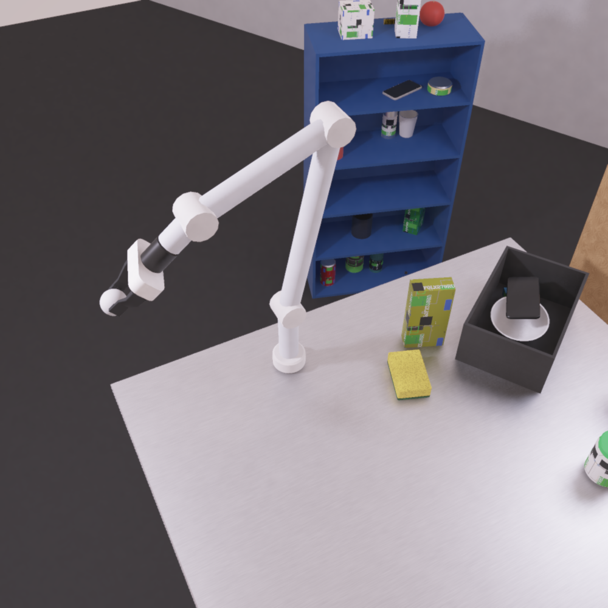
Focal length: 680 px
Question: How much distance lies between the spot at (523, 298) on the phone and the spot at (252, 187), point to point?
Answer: 76.6 cm

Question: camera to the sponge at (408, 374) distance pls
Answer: 149.7 cm

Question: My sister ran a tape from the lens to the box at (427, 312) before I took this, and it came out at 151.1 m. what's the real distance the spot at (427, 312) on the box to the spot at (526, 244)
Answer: 191.2 cm

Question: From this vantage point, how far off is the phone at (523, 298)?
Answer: 157.6 cm

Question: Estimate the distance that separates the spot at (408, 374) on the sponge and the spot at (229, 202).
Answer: 61.2 cm

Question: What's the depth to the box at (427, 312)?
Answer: That 151.1 m doesn't fit this picture. I'd estimate 151.1 cm.

